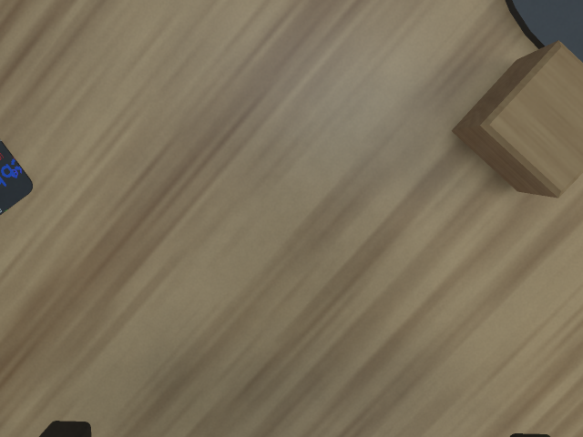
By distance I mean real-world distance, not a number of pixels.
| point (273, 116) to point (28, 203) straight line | 0.082m |
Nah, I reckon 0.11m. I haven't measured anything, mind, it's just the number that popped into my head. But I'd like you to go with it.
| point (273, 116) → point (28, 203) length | 0.082m |
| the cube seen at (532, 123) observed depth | 0.125m |
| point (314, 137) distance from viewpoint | 0.154m |
